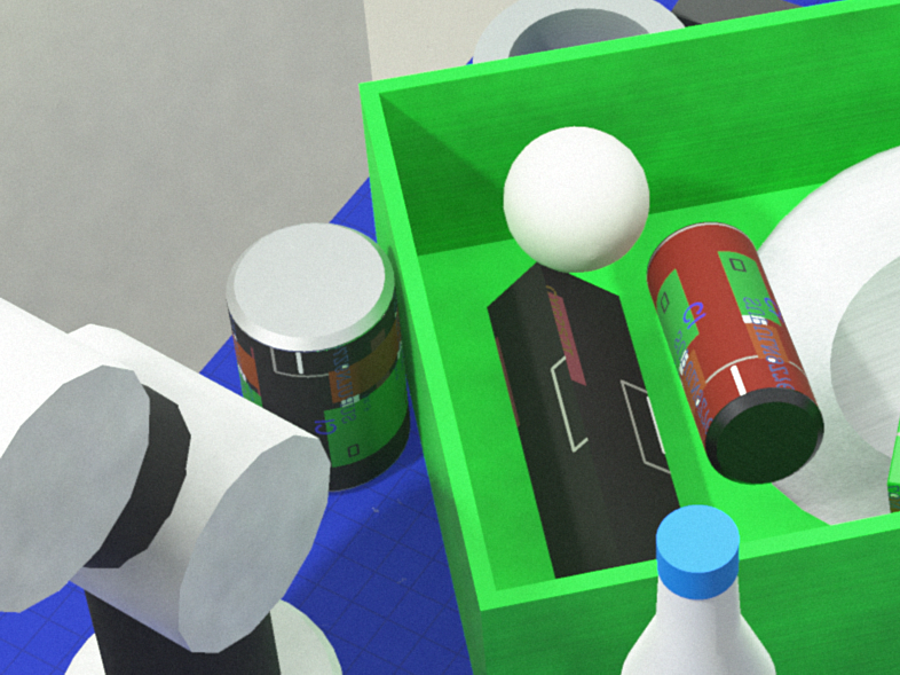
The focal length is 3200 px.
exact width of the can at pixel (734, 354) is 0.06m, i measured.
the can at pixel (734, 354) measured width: 0.06m
